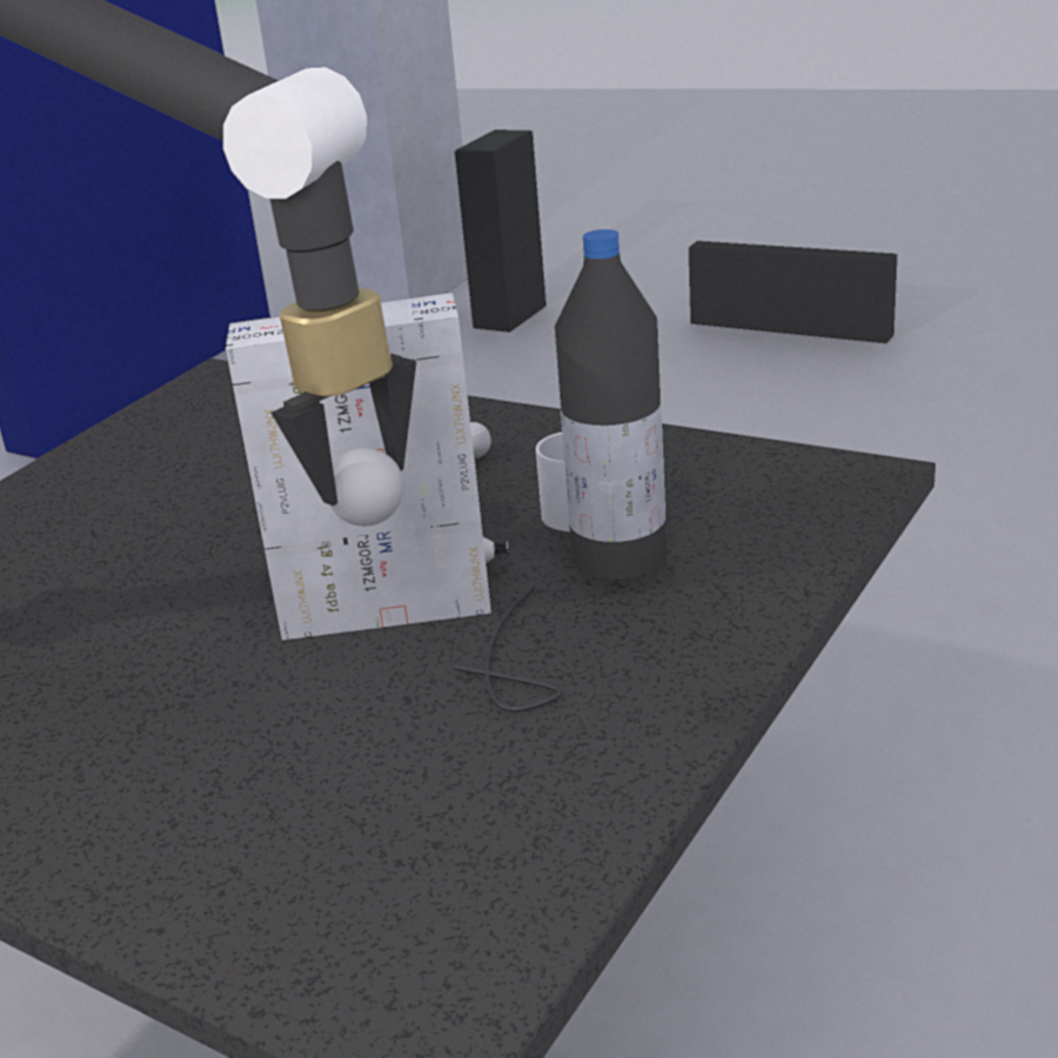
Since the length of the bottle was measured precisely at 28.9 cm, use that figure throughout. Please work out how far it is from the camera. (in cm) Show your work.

Physical span = 28.9 cm (given)
Endpoints: (602, 229), (616, 578)
Span in pixels = sqrt((616 - 602)^2 + (578 - 229)^2) = 349 px
Focal length ≈ 1420 px
Depth = focal length * physical span / span in pixels = 1420 * 28.9 / 349 = 117.6 cm
